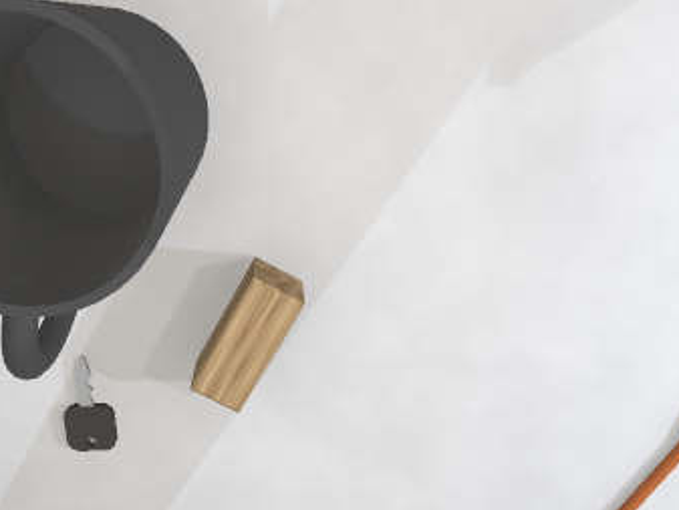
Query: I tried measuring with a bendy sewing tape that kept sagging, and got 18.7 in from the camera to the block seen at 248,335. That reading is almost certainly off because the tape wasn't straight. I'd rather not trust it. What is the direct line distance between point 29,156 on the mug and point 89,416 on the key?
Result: I get 4.3 in.
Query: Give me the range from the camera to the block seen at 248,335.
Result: Close to 10.7 in.
